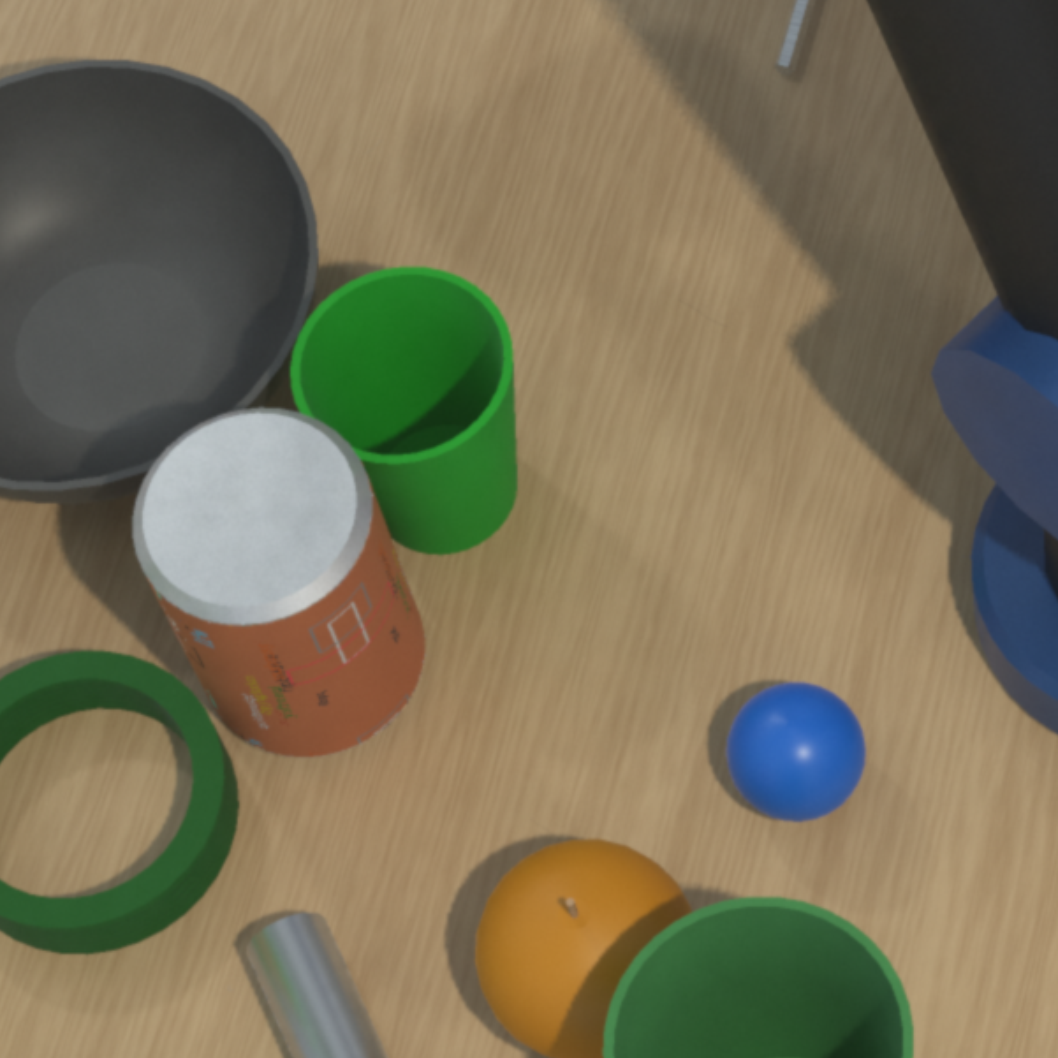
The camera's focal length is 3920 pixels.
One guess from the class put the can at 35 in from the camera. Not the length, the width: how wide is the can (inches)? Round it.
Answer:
Close to 3 in.
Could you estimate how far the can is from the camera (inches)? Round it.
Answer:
The can sits about 47 in away.
